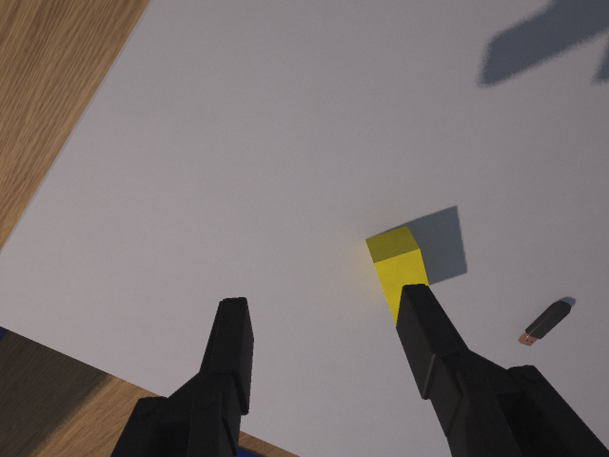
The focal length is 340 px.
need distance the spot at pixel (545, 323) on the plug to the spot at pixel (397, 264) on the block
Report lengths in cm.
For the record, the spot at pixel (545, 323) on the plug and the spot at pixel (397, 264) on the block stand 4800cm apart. It looks closer to 17.7cm, so I'd double-check that 4800cm.
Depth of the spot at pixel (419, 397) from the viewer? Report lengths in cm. 36.8cm
